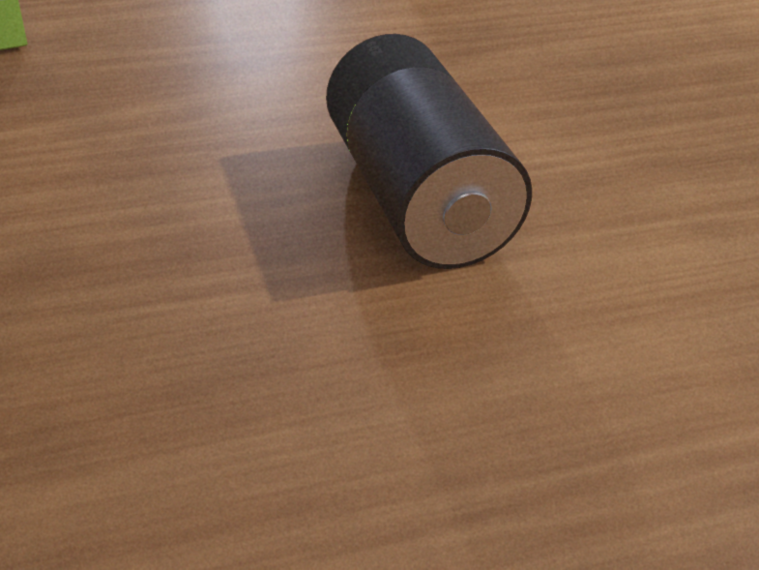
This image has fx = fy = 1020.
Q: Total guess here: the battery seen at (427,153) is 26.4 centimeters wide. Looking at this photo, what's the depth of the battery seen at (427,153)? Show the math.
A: Actual size: about 3.2 cm
Edge pixels: (372, 191), (477, 107)
Size in pixels = sqrt((477 - 372)^2 + (191 - 107)^2) = 134 px
Distance = focal length * actual size / size in pixels = 1020 * 3.2 / 134 = 24.4 cm
